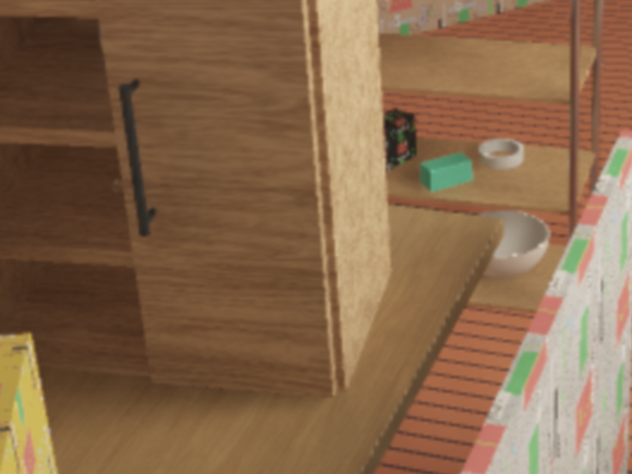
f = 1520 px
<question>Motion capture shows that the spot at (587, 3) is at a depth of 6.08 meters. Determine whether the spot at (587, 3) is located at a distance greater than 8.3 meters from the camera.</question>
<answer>no</answer>
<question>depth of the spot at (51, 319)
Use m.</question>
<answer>2.33 meters</answer>
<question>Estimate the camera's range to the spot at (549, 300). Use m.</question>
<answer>1.99 meters</answer>
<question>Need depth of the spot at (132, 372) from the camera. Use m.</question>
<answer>2.23 meters</answer>
